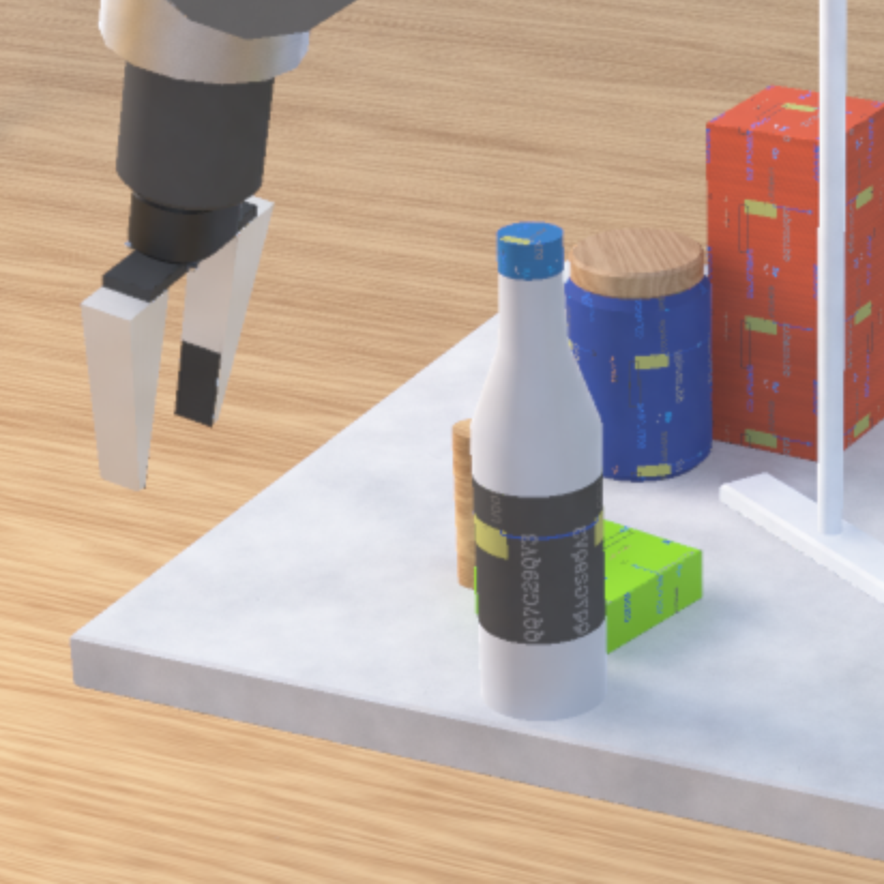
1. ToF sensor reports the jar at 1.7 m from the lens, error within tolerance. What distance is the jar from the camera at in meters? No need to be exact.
1.7 m
